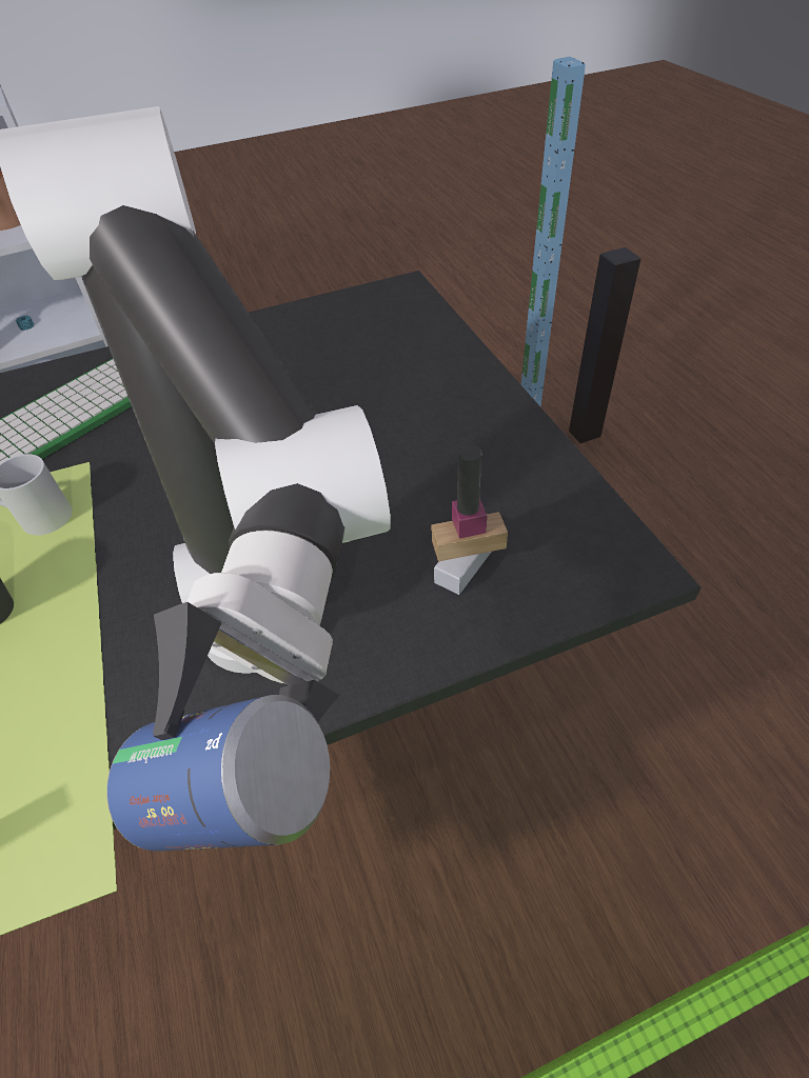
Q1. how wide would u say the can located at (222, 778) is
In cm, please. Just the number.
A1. 7

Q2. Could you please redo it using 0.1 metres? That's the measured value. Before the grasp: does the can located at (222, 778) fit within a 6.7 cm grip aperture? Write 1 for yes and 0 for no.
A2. 0

